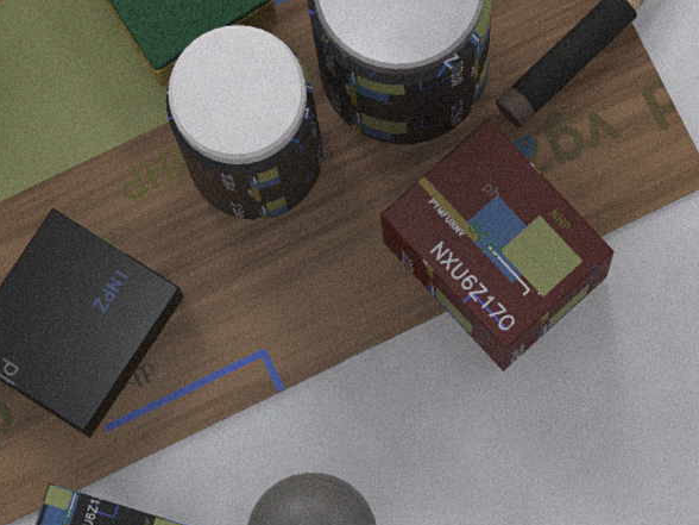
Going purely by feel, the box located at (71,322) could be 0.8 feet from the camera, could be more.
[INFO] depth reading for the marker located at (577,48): 5.1 feet
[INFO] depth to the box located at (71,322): 5 feet
